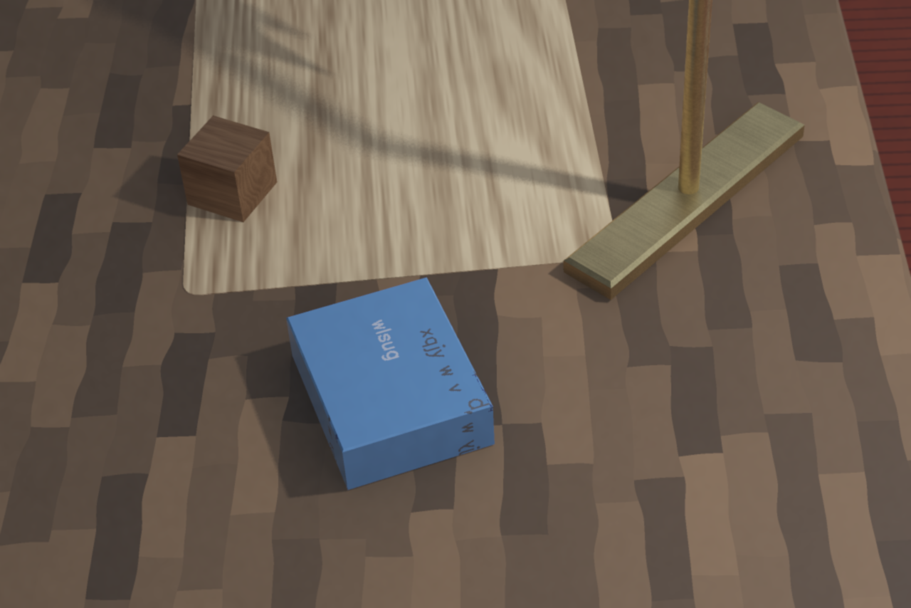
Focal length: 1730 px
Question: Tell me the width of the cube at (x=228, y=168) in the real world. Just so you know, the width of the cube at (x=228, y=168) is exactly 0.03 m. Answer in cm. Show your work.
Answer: True size ≈ 3.0 cm (as stated)
There's nothing to calculate: the width is 3.0 cm.
